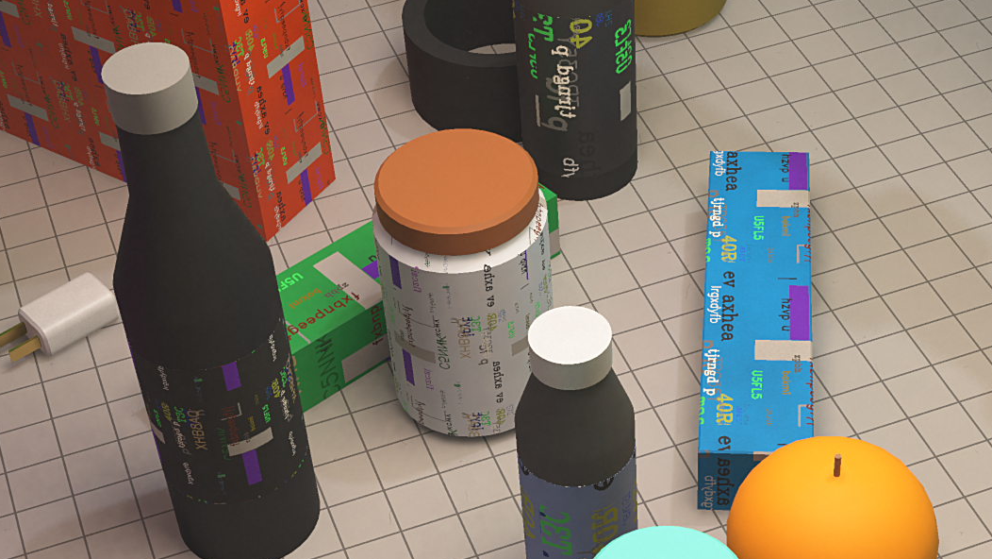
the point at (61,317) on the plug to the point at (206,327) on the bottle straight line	20.8 cm
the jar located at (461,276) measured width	7 cm
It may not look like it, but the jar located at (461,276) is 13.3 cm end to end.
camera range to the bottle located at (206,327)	72.7 cm
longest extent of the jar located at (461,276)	13.3 cm
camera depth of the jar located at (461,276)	79.6 cm
